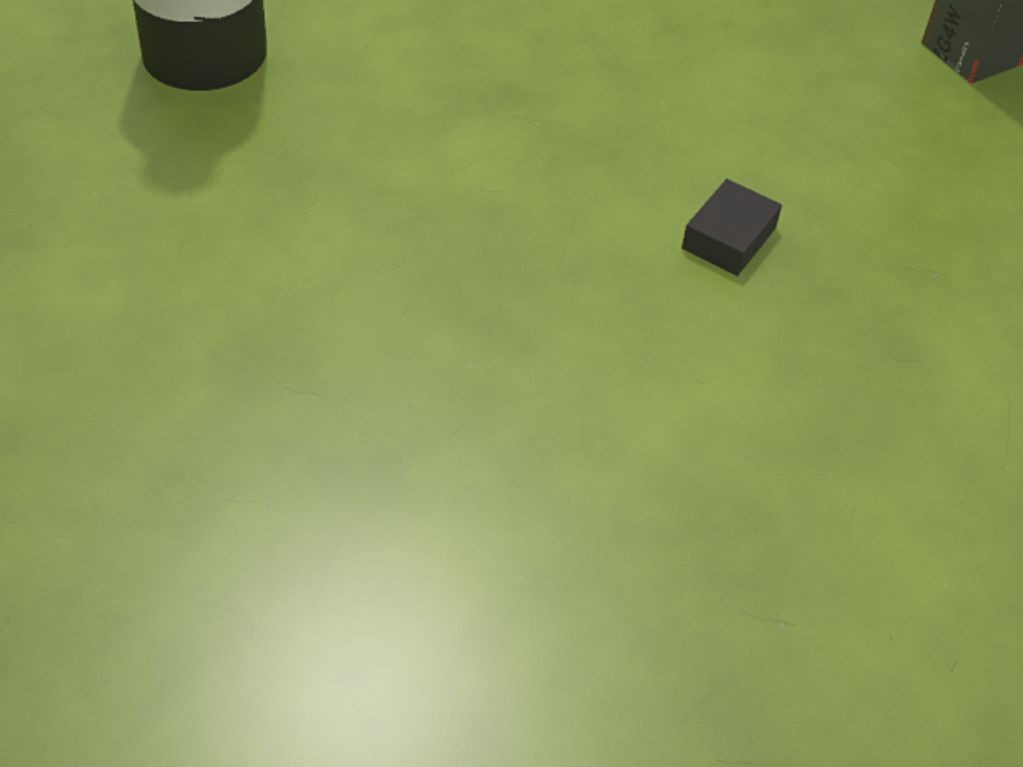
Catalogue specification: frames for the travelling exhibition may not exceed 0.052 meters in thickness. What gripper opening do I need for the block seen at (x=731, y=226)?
The physical width of the block seen at (x=731, y=226) comes out to 0.03 meters.
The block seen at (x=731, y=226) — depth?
The z-distance from the camera to the block seen at (x=731, y=226) is 0.572 meters.
